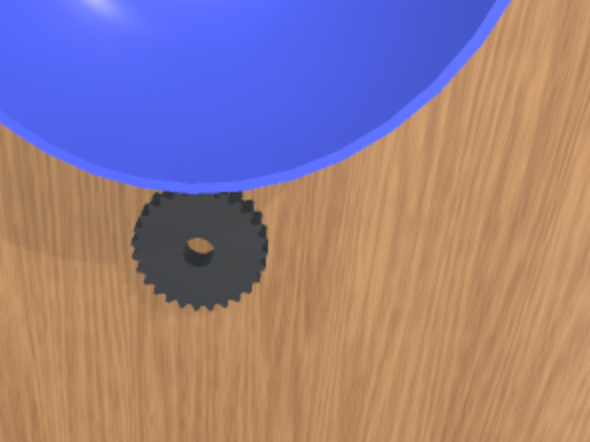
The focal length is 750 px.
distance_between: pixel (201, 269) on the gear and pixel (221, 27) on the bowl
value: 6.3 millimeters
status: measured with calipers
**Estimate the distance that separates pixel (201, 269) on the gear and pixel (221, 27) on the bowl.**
About 82 millimeters, going by the photo. Is 6.3 millimeters a typo?

